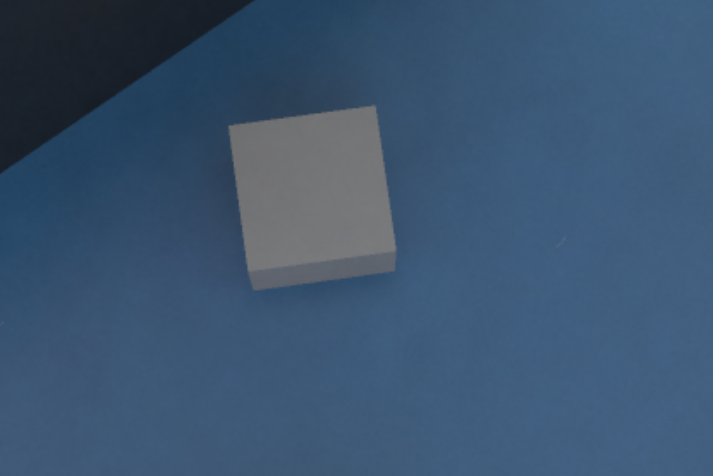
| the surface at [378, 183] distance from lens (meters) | 0.72 |
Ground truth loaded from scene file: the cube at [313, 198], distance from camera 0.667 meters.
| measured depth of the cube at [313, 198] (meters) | 0.667 |
